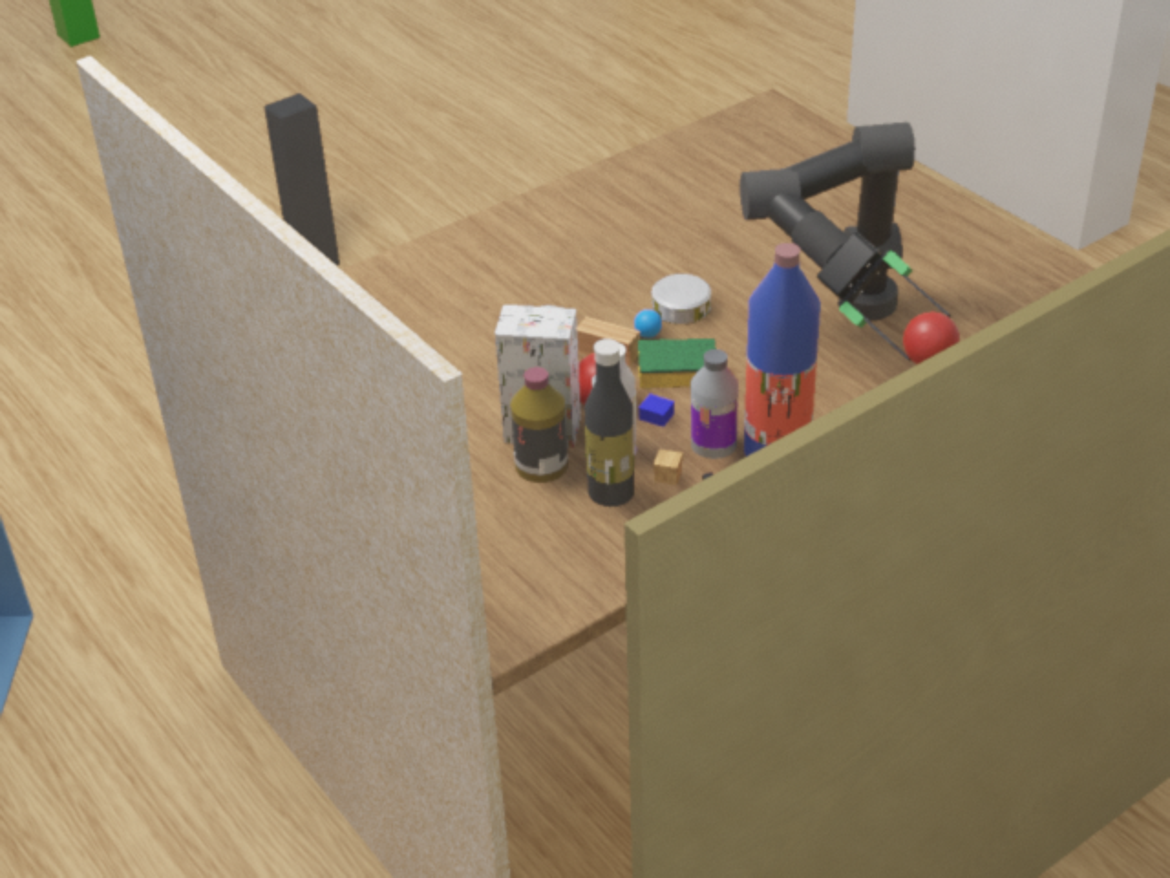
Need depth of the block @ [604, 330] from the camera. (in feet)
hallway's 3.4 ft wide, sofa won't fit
8 ft
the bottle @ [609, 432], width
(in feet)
0.2 ft
